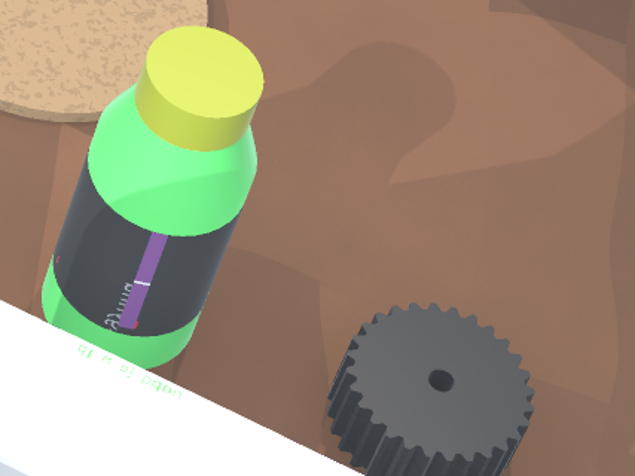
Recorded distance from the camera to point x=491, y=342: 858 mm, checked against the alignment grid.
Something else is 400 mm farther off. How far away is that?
1258 mm
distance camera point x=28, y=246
862 mm
